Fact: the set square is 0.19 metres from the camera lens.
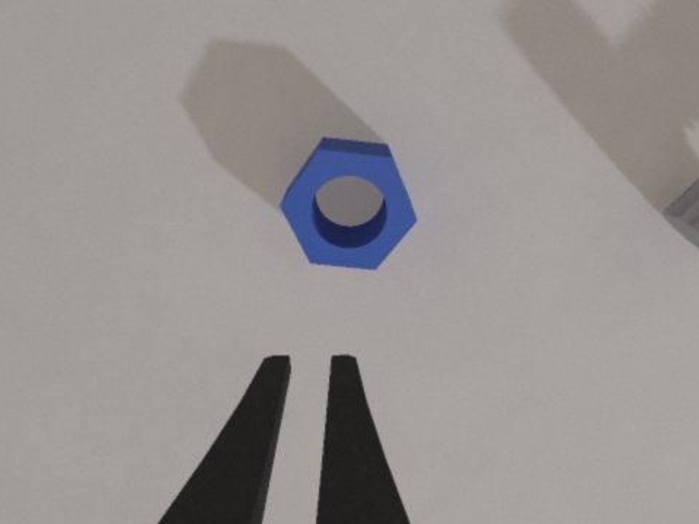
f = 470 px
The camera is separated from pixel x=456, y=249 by 0.148 metres.
